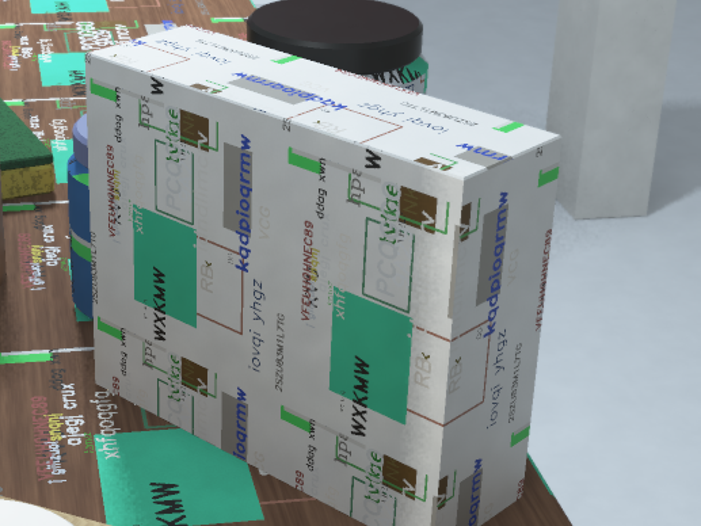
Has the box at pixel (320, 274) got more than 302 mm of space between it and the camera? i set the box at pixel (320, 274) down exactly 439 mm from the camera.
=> yes
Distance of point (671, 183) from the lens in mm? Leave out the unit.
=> 2382
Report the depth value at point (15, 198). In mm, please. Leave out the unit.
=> 671
